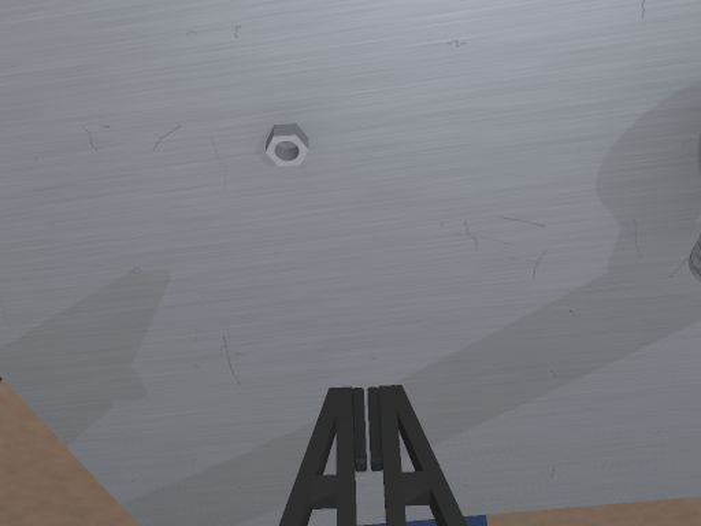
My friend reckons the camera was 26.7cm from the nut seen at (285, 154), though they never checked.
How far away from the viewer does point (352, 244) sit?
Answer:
27.3cm
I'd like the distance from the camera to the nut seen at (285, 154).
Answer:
23.4cm
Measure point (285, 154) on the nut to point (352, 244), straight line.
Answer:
5.4cm
